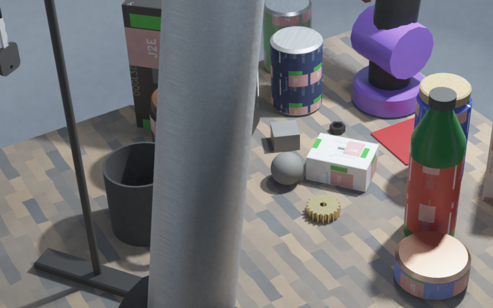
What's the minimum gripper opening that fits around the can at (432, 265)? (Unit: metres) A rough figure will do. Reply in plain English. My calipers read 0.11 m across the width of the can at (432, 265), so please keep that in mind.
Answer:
It's 0.11 m, as stated.
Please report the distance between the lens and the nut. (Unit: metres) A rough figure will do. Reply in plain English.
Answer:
1.74 m from the camera.
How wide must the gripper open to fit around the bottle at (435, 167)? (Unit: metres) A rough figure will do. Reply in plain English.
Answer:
0.08 m
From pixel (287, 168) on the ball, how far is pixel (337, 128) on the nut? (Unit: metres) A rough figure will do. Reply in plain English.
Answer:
0.19 m
